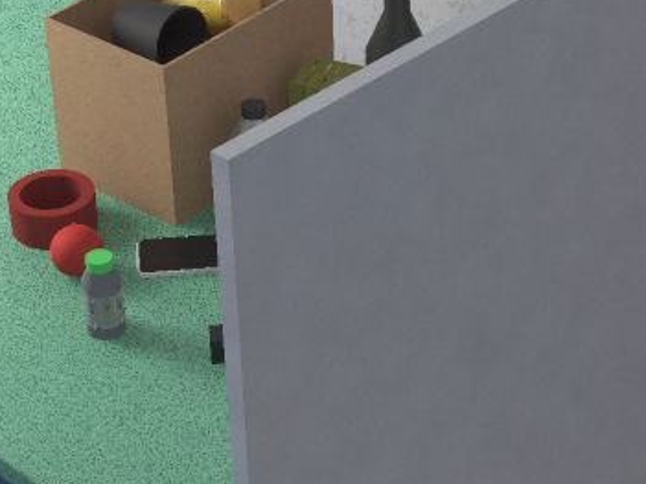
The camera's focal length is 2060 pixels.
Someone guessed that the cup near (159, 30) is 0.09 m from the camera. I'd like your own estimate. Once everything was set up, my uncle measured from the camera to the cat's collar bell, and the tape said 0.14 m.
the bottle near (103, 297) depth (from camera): 2.27 m
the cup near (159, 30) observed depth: 2.44 m
